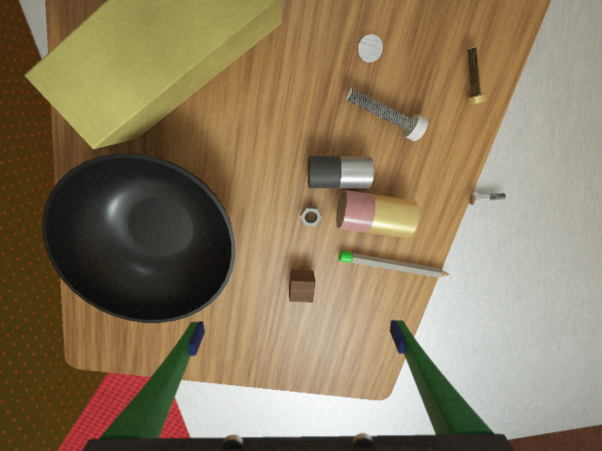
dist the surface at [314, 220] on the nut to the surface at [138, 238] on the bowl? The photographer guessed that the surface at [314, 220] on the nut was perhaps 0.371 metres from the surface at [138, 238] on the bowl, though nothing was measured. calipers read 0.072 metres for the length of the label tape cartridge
That's roughly 0.154 metres.
